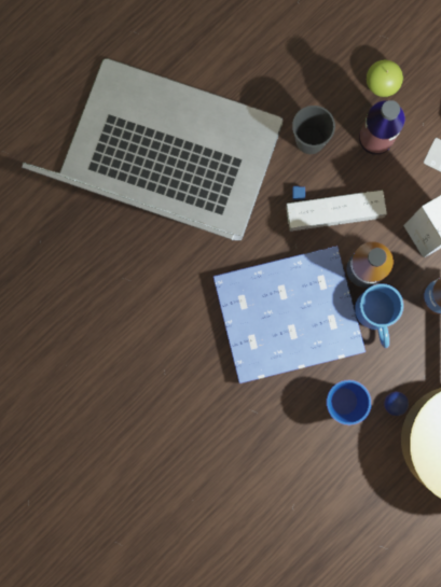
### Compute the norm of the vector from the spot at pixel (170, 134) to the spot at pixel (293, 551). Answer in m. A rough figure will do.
approx. 0.8 m

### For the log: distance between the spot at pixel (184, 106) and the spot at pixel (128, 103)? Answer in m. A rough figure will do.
approx. 0.1 m

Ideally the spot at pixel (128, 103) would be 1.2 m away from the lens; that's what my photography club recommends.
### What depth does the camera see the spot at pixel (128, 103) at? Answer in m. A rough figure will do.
approx. 1.7 m

